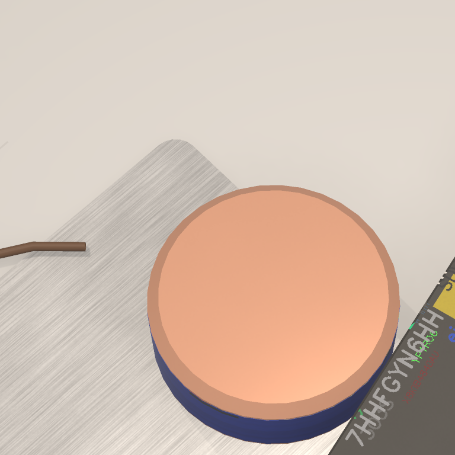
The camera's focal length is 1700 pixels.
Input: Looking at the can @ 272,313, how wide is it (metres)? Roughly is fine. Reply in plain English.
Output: The physical width of the can @ 272,313 comes out to 0.08 m.
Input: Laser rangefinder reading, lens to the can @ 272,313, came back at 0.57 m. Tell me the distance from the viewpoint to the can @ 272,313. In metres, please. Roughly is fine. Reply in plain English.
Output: The can @ 272,313 sits 0.57 m from the camera.
